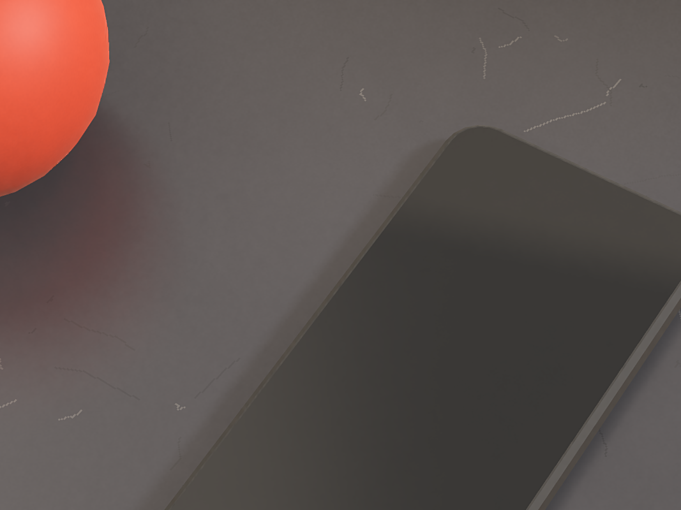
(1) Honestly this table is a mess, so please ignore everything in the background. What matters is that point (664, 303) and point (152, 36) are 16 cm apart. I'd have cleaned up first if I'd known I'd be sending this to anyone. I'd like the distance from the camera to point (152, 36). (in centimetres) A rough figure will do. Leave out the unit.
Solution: 70
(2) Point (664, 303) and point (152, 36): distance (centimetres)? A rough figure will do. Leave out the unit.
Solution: 16
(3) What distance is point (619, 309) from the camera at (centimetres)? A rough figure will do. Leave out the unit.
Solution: 63
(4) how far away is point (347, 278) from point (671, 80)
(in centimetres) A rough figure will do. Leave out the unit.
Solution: 11
